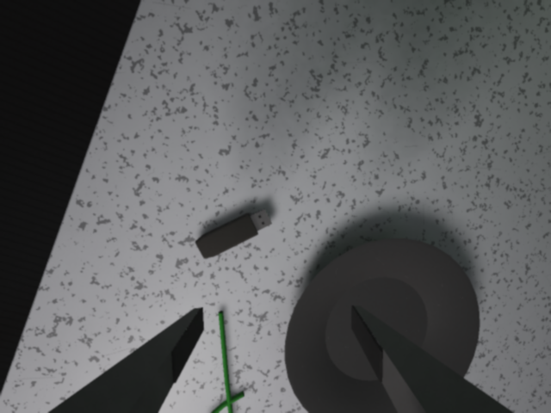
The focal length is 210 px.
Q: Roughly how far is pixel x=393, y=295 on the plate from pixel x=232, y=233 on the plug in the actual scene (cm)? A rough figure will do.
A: 14 centimeters
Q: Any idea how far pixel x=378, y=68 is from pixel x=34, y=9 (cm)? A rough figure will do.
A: 124 centimeters
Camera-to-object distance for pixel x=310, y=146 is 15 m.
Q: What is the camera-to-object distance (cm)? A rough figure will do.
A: I think there's been a mix-up: it looks like 15 centimeters, not 15 m.
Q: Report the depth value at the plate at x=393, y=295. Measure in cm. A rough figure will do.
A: 17 centimeters
